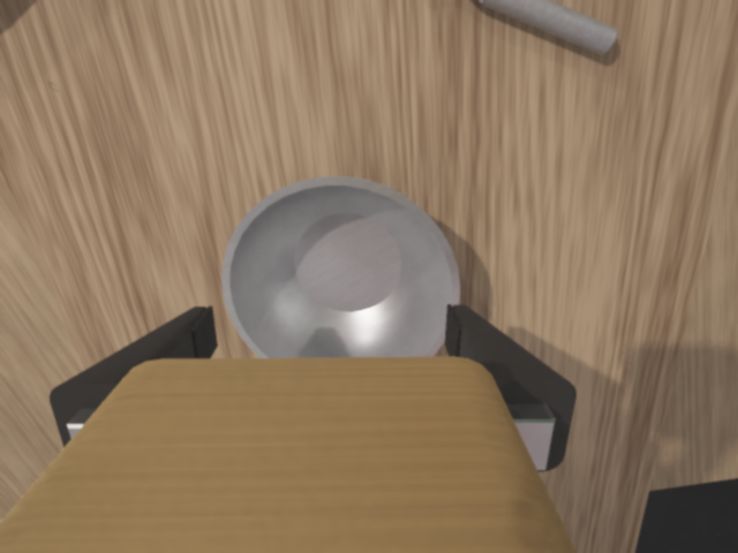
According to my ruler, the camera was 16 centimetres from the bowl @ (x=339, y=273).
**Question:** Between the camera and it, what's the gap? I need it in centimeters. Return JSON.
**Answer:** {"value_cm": 16}

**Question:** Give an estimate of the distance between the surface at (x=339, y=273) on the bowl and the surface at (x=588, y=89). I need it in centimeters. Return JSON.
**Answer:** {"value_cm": 9.7}

